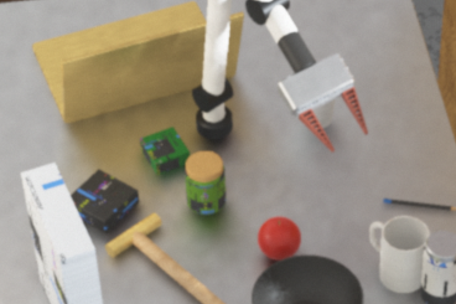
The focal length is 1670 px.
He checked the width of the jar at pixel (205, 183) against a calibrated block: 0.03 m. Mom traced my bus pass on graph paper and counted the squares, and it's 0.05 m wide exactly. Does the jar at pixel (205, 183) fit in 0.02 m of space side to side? no
